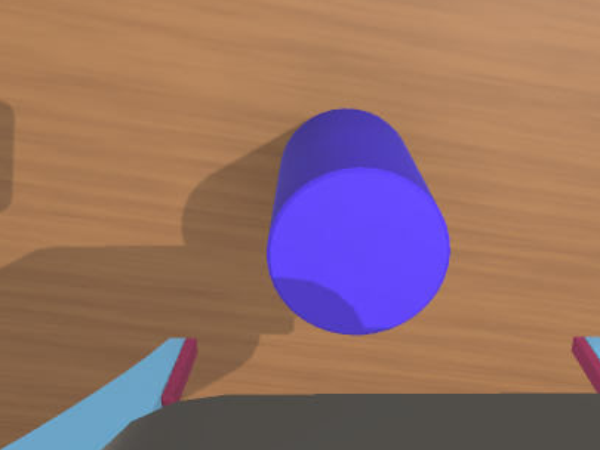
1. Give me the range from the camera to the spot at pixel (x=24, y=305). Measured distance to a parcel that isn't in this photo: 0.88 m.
Roughly 0.266 m
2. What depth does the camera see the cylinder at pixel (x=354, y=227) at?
Roughly 0.168 m
